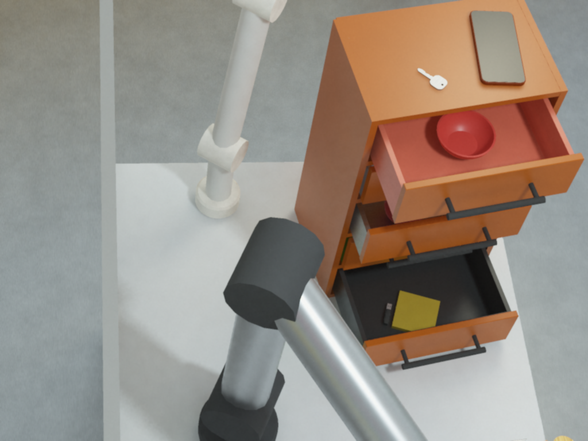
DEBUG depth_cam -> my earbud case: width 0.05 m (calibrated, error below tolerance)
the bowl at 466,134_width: 0.09 m
